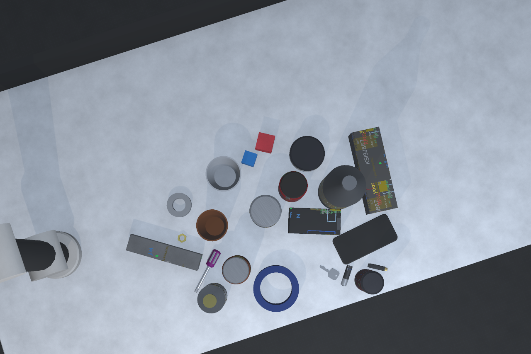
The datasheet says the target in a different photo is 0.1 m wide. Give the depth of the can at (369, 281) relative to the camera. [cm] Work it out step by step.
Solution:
Actual size ≈ 5.1 cm
Edge pixels: (364, 291), (374, 271)
Size in pixels = √((374 - 364)² + (291 - 271)²) = 22 px
Focal length ≈ 810 px
Distance = focal length · actual size / size in pixels = 810 · 5.1 / 22 = 187.8 cm
